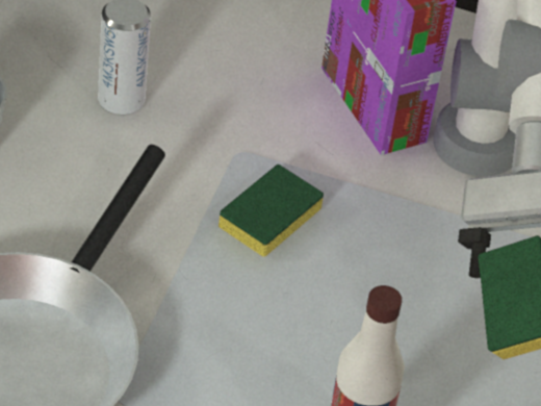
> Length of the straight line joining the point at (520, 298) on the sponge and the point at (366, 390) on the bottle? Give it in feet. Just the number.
0.5
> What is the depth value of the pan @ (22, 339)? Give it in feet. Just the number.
6.7
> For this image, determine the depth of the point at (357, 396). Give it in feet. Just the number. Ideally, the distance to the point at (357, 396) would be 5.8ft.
6.2
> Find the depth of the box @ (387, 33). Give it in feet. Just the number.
7.2
